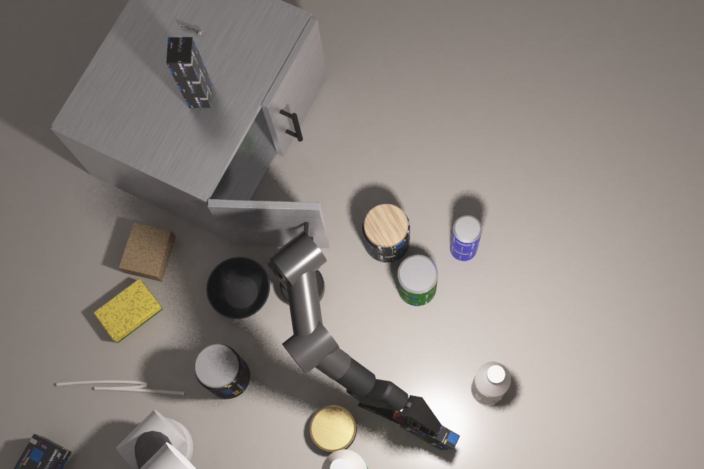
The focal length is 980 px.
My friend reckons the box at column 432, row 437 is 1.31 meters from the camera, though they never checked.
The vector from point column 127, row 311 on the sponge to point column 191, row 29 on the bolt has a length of 0.55 meters.
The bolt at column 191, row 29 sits 1.8 meters from the camera.
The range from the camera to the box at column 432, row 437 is 1.71 meters.
